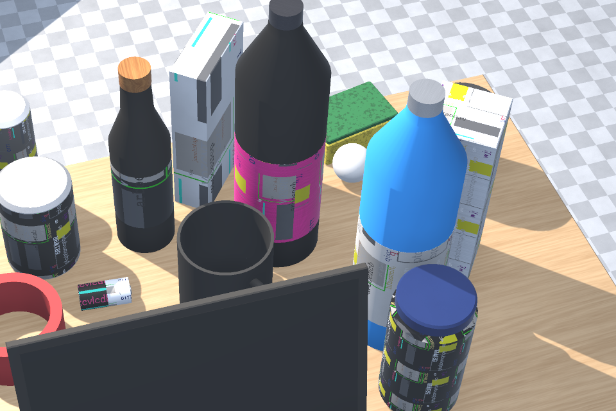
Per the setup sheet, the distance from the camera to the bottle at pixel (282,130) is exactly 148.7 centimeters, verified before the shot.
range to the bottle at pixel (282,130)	148.7 centimeters
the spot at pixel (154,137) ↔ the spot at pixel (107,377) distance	32.4 centimeters
